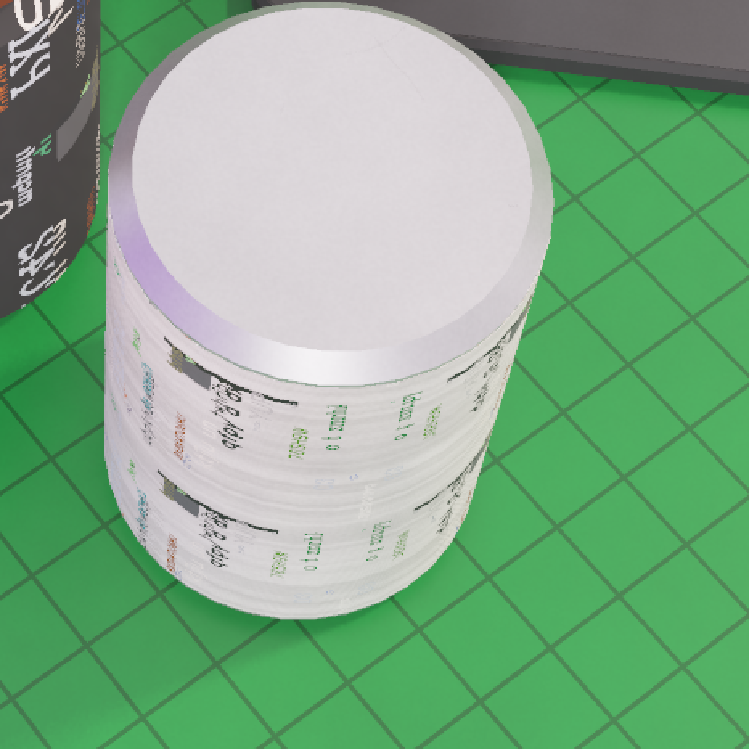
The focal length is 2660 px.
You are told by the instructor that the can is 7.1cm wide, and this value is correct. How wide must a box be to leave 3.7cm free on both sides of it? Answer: 14.5cm
